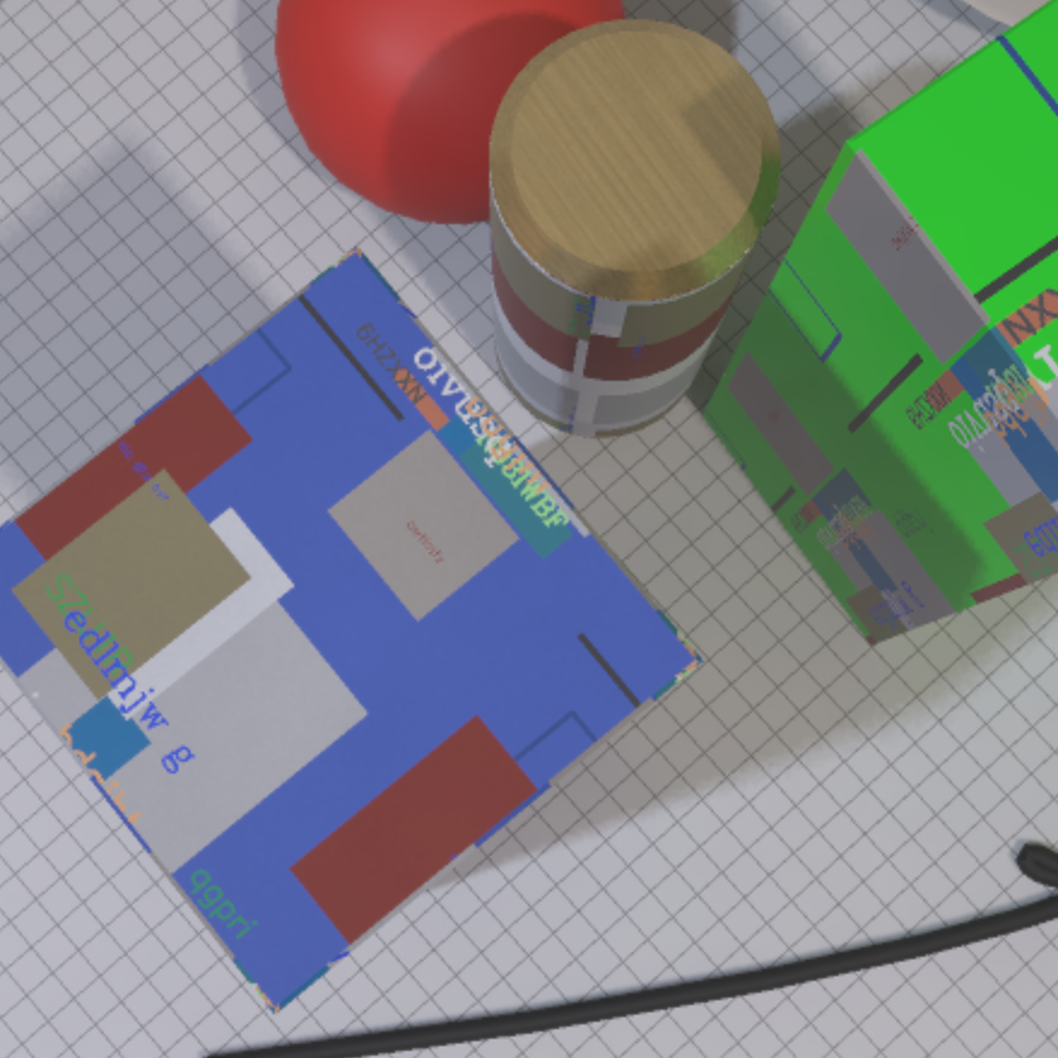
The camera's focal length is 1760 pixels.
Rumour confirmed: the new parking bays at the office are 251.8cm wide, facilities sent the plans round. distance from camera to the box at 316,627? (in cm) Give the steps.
Real size ≈ 7.1 cm
Endpoints: (103, 797), (525, 448)
Size in the image = sqrt((525 - 103)^2 + (797 - 448)^2) = 548 px
Distance = focal length * real size / size in the image = 1760 * 7.1 / 548 = 22.8 cm
